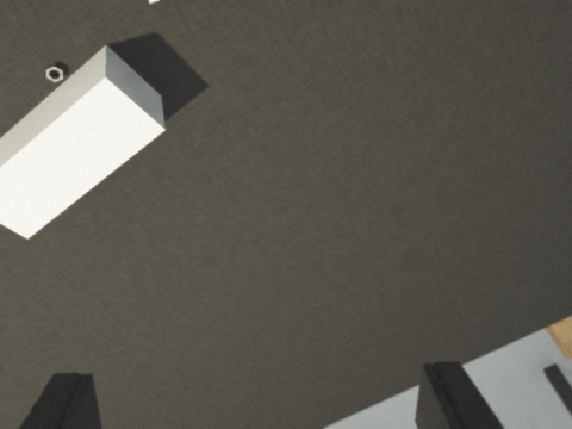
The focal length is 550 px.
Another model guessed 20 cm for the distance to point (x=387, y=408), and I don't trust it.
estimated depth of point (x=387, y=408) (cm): 218
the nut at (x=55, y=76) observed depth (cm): 35
